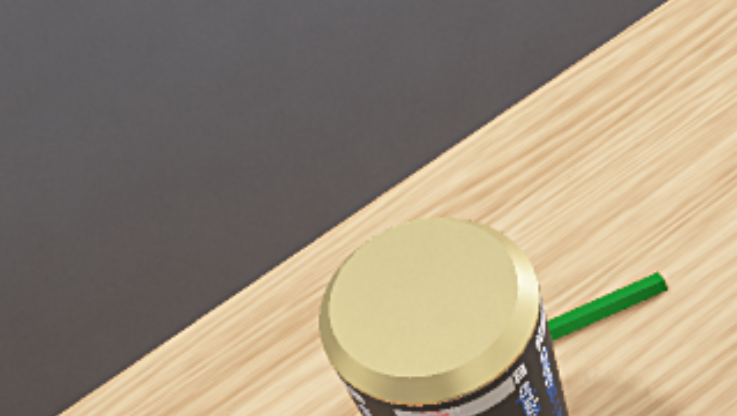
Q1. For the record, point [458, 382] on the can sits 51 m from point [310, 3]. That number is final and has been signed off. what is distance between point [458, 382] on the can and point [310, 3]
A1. It looks closer to 51.4 cm, so I'd double-check that 51 m.

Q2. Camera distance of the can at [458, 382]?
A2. About 17.5 cm

